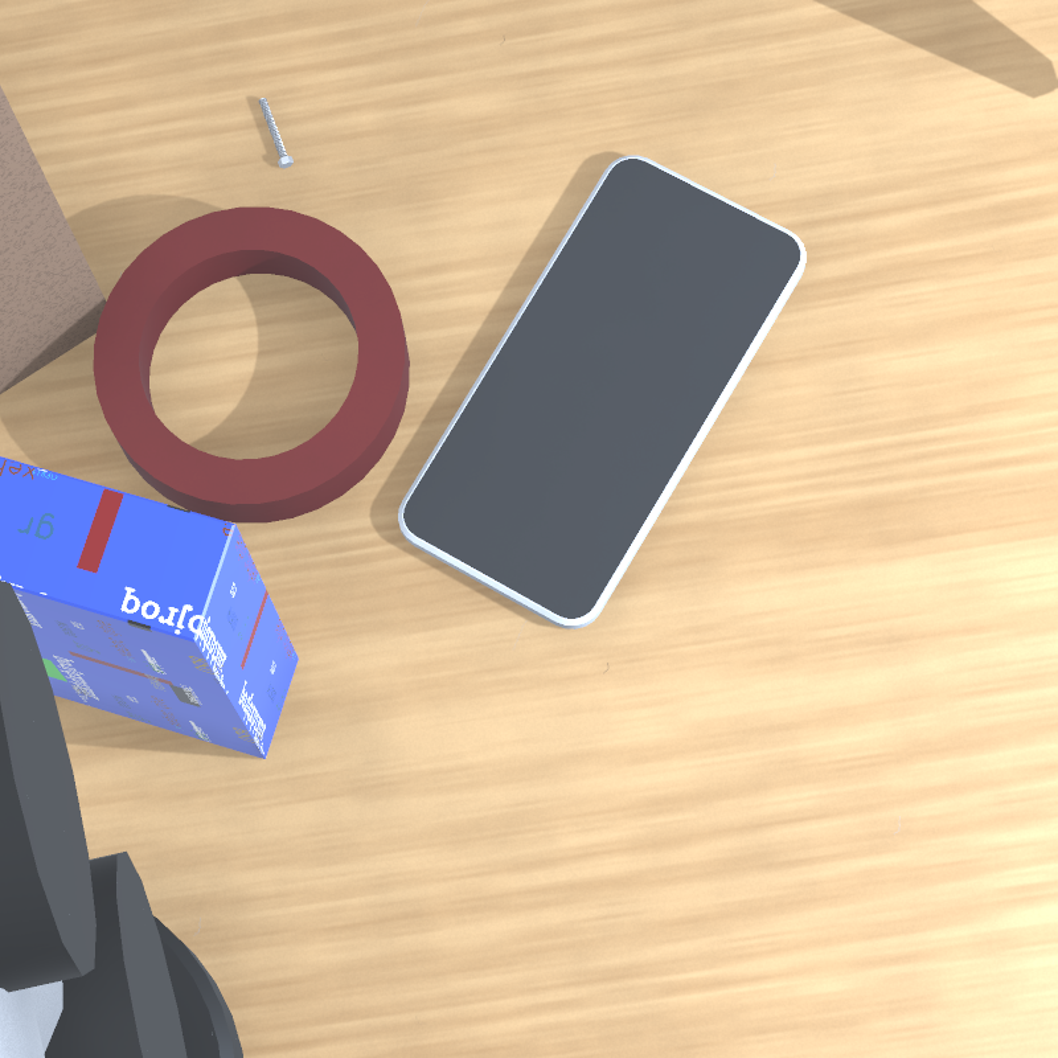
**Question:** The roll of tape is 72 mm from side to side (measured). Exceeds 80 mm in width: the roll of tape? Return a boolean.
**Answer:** false

